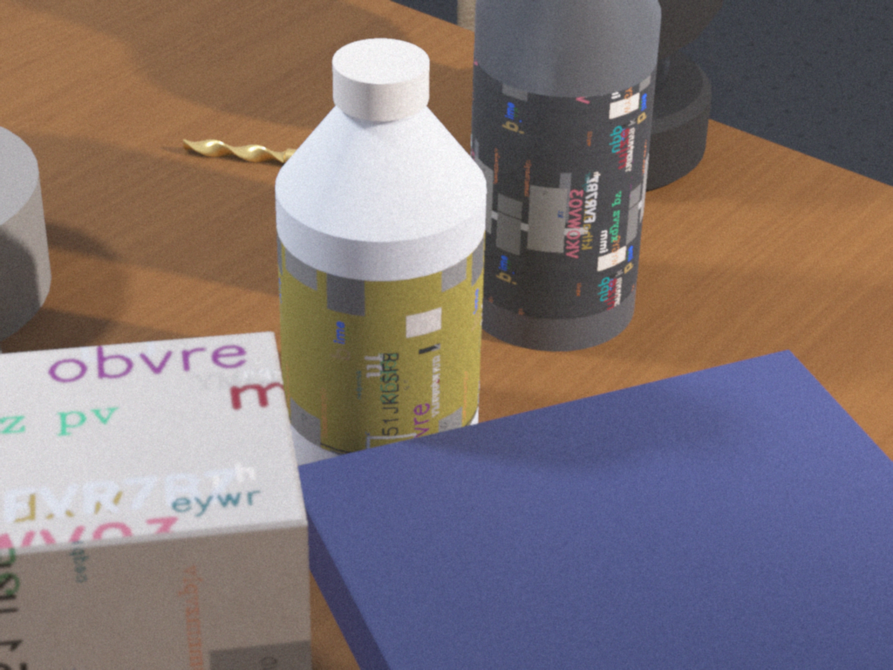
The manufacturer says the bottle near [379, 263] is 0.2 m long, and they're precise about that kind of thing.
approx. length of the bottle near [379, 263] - 0.2 m
